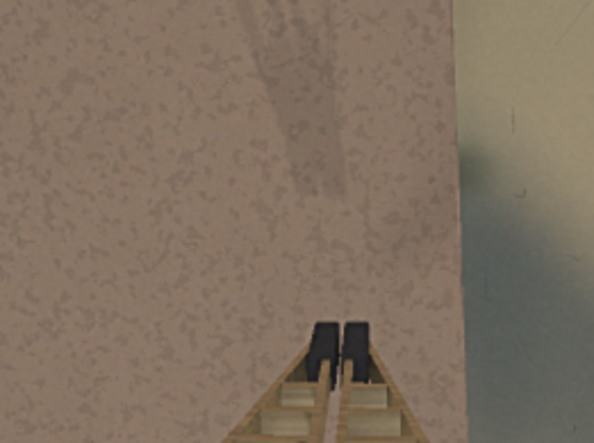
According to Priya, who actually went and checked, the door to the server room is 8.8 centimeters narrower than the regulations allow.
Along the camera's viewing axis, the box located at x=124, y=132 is 17.2 centimeters out.
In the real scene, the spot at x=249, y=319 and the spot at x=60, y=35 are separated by 9.4 centimeters, point to point.
